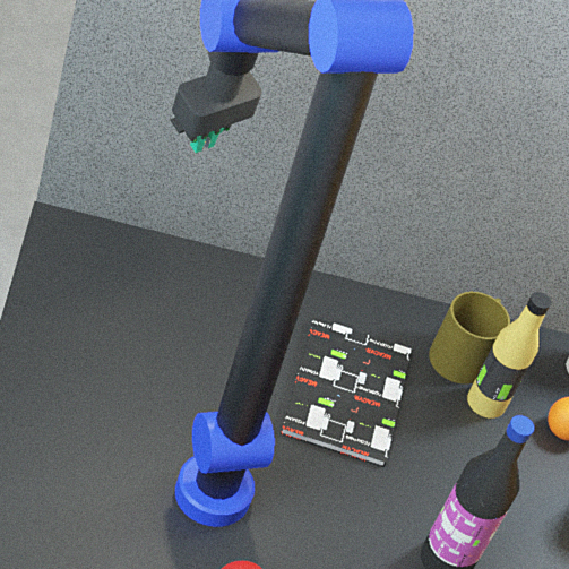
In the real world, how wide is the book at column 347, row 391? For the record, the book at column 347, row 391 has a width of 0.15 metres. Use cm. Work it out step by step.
True span = 15.0 cm (from the question)
There's nothing to calculate: the width is 15.0 cm.
